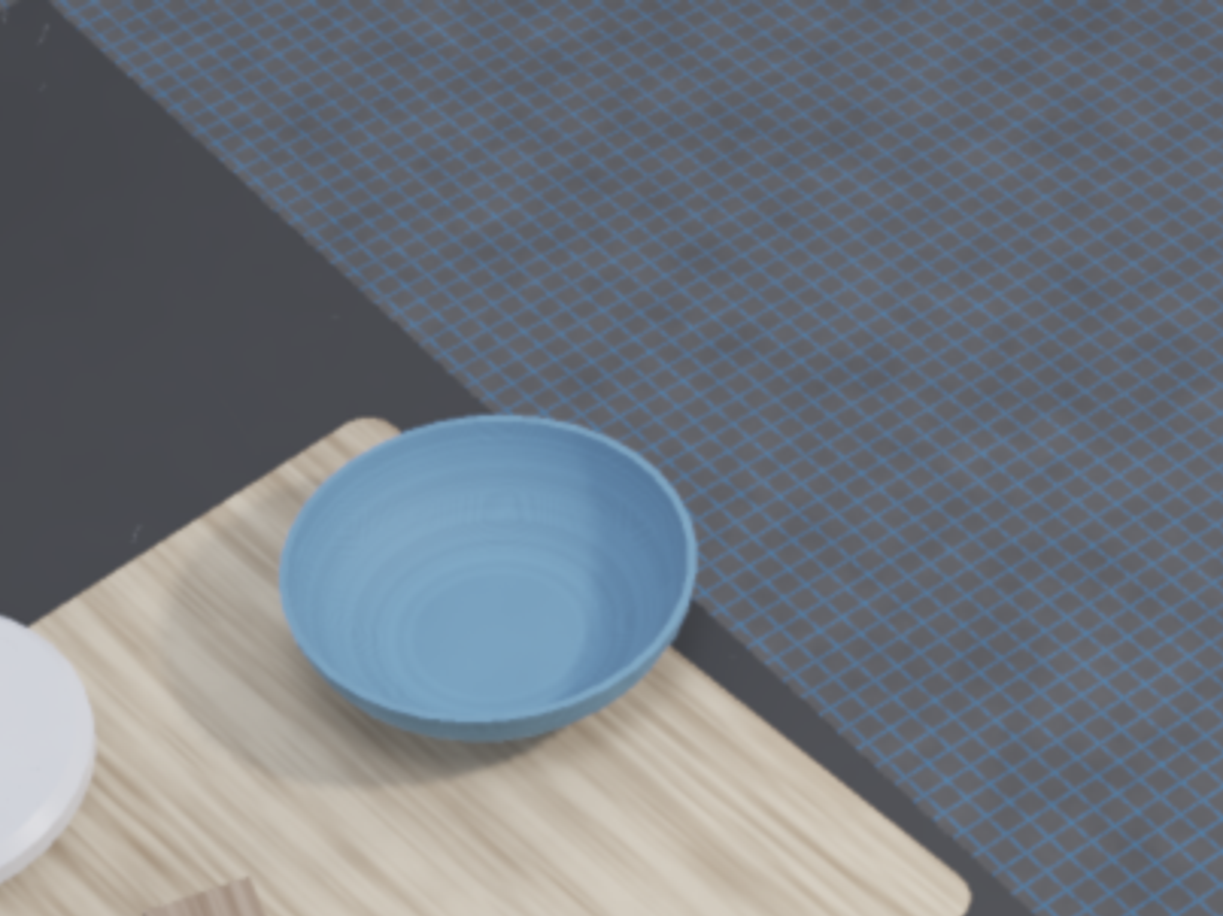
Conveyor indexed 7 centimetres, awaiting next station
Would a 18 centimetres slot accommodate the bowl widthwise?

Yes.

